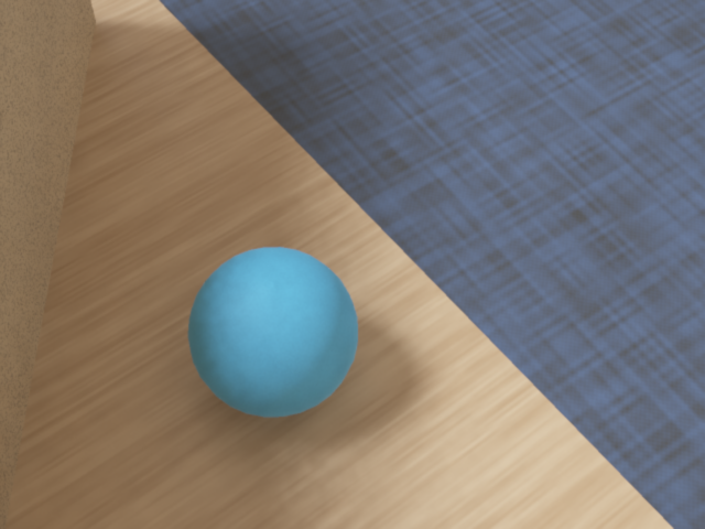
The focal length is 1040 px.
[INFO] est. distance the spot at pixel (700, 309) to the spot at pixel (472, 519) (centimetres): 12.3
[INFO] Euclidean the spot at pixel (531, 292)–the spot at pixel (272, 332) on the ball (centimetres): 11.8
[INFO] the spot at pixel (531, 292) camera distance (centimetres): 39.4
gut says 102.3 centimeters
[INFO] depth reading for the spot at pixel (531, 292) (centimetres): 39.4
